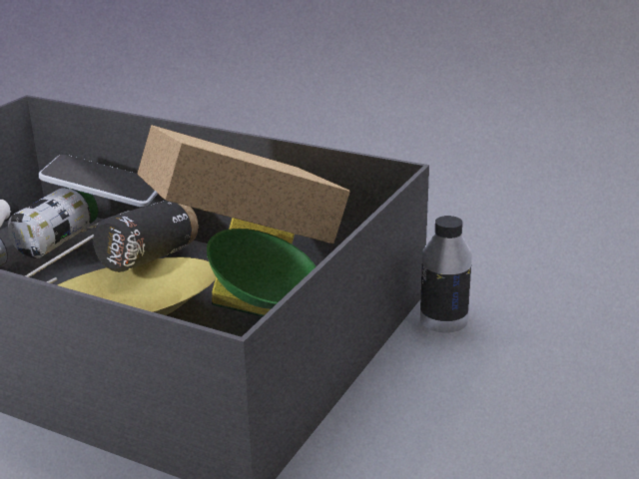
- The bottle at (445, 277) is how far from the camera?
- About 101.3 cm
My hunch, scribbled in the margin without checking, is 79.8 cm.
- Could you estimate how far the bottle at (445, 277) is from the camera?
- About 101.3 cm
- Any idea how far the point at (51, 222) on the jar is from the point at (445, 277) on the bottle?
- About 48.6 cm
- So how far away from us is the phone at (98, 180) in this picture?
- About 117.4 cm
